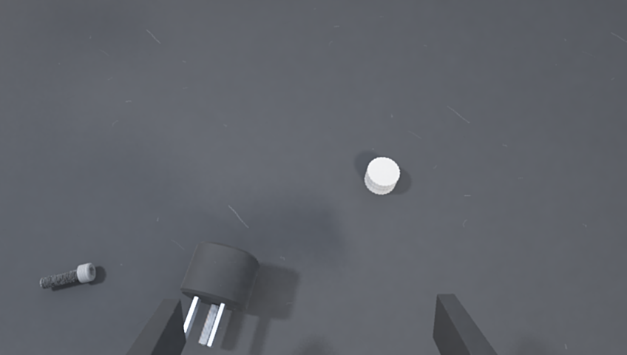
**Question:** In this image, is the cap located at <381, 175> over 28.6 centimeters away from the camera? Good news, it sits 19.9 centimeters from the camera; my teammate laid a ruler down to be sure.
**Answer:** No

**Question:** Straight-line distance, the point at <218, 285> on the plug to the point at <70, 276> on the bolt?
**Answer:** Straight-line distance, the point at <218, 285> on the plug to the point at <70, 276> on the bolt: 7.9 centimeters.

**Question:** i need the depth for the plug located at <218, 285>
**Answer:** The range from the camera to the plug located at <218, 285> is 15 centimeters.

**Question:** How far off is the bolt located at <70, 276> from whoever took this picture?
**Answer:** The camera sees the bolt located at <70, 276> at a depth of 17.5 centimeters.

